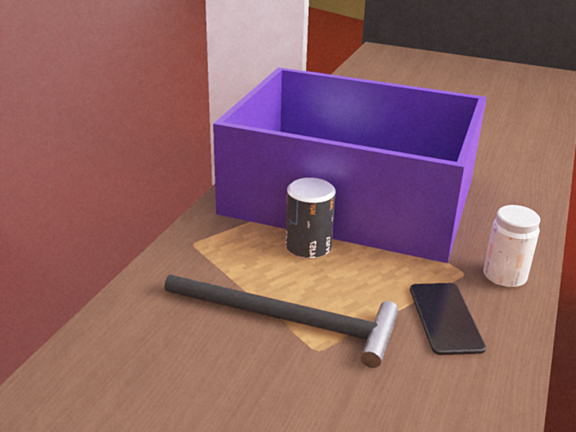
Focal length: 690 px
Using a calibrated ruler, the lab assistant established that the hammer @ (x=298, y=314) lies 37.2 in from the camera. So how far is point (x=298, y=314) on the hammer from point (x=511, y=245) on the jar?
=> Straight line: 12.8 in.
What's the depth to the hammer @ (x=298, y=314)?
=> 37.2 in from the camera.
